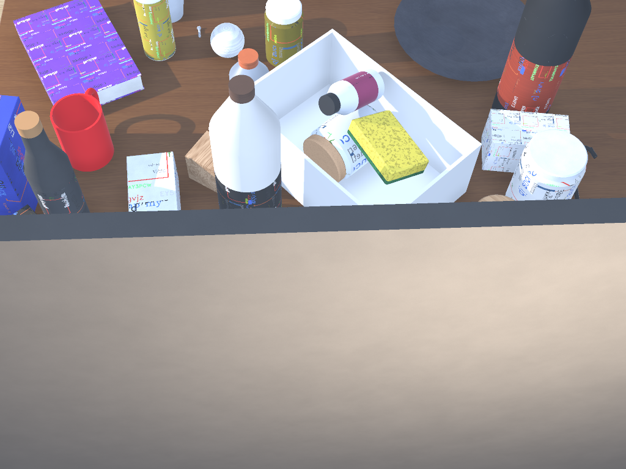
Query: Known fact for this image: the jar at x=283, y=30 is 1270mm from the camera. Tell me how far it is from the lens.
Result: 1270mm
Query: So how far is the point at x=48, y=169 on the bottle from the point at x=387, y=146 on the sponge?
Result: 456mm
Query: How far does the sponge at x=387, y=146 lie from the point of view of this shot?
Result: 1129mm
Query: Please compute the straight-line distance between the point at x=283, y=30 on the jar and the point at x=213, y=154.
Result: 350mm
